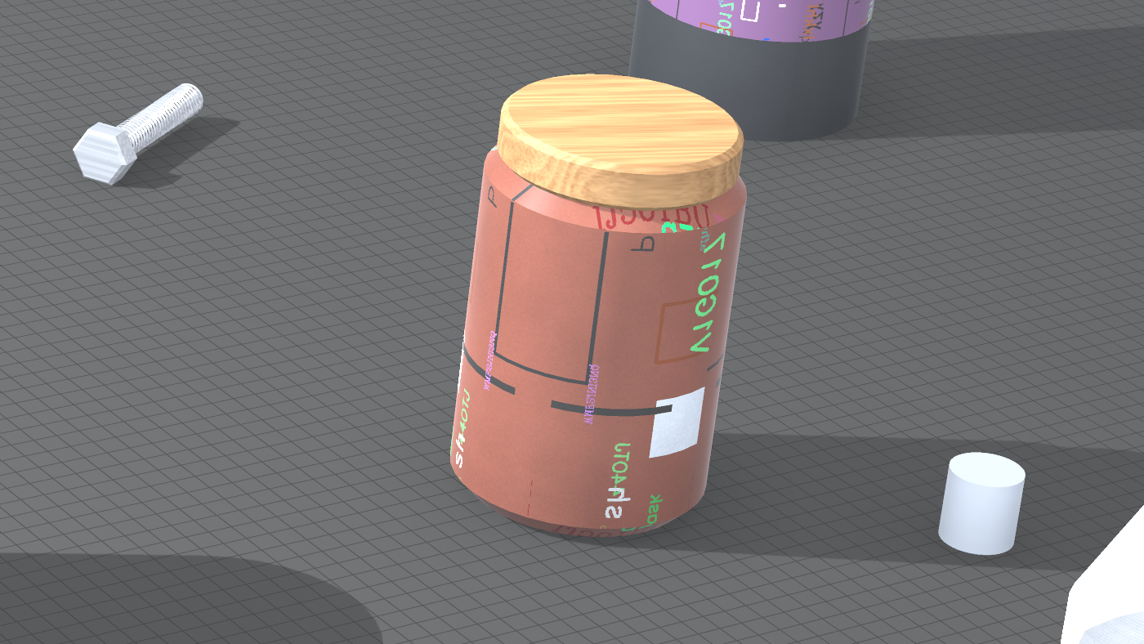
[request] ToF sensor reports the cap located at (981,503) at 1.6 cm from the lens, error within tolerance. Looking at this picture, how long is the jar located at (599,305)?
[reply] roughly 0.14 metres
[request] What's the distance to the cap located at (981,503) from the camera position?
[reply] That 1.6 cm doesn't fit this picture. I'd estimate 1.65 metres.
